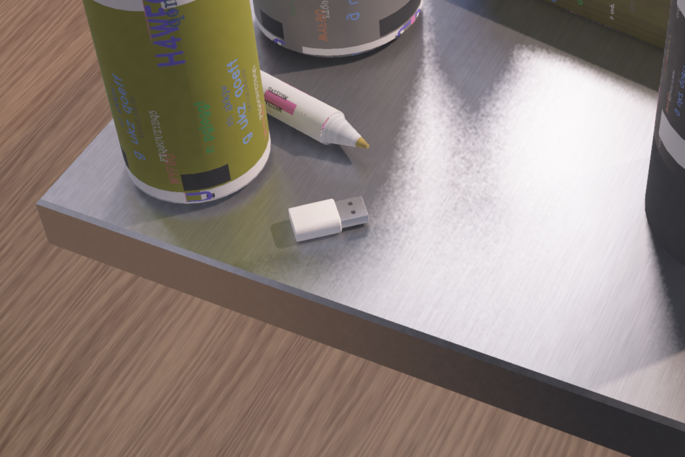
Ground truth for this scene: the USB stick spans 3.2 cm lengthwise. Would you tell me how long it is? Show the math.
True size = 3.2 cm (as stated)
No estimate is needed, so the answer is 3.2 cm.
